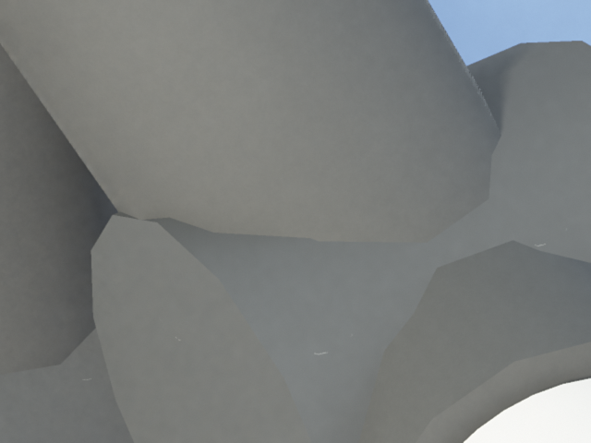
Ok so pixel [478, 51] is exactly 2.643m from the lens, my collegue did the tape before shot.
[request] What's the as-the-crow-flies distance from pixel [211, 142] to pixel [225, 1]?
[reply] 0.027m
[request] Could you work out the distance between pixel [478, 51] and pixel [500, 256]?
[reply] 2.358m
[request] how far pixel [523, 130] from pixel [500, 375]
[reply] 0.07m
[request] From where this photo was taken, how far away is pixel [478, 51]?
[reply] 2.643m
